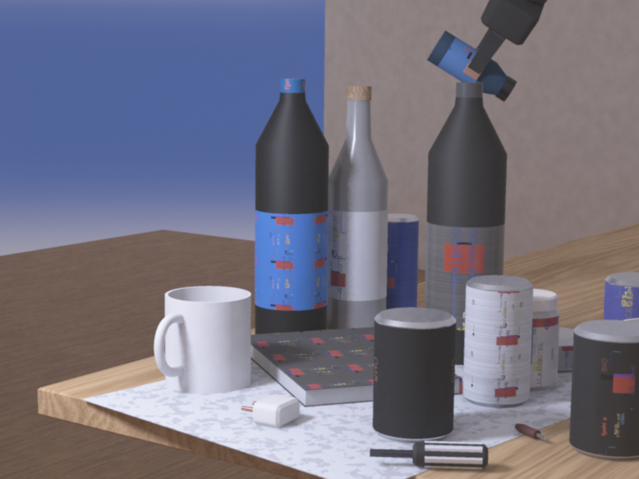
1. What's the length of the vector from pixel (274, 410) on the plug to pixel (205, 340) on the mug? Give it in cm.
14.5
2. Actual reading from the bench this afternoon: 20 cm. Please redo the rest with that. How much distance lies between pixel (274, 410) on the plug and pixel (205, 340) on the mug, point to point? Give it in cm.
20
